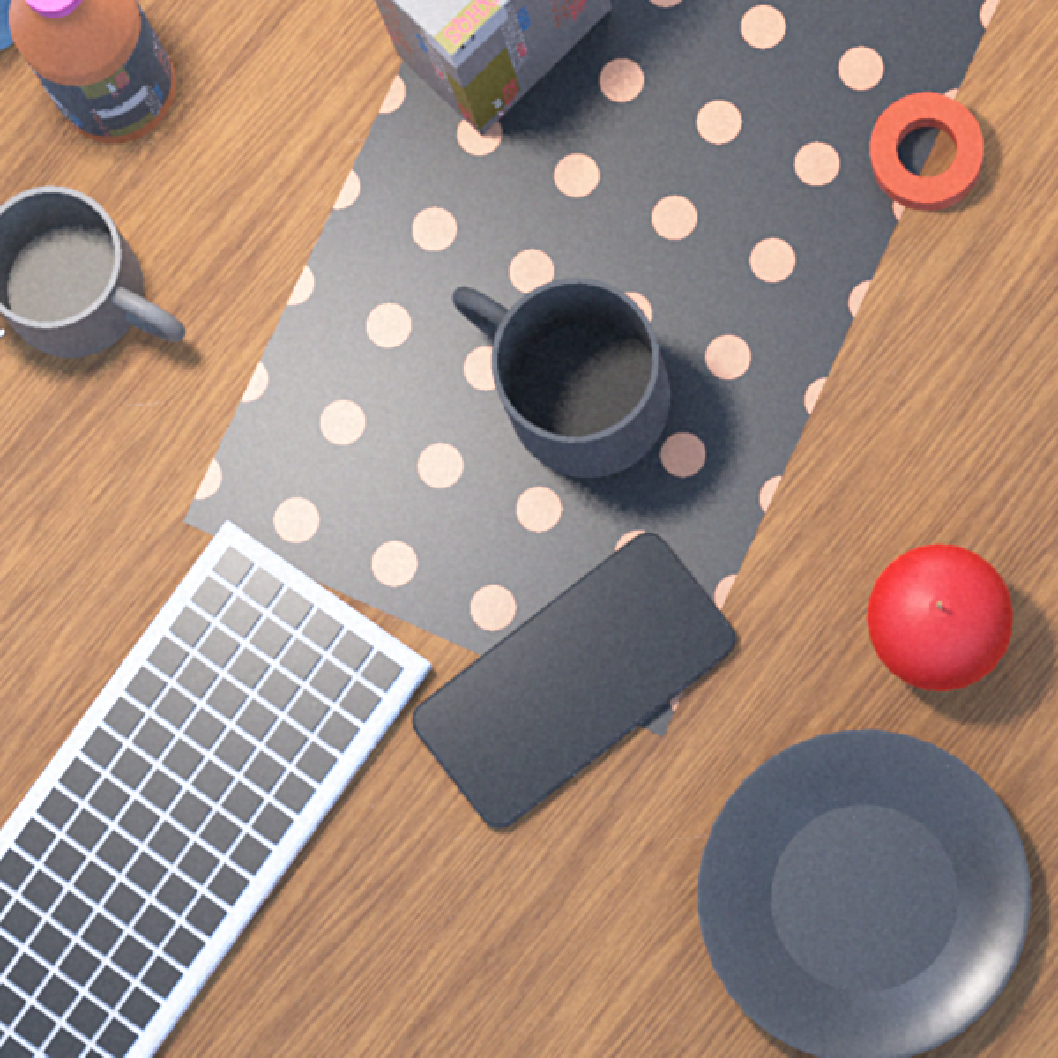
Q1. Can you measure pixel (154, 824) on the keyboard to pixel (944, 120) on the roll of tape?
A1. About 0.54 m.

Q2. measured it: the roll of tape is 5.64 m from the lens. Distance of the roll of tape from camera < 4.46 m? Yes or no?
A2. No.

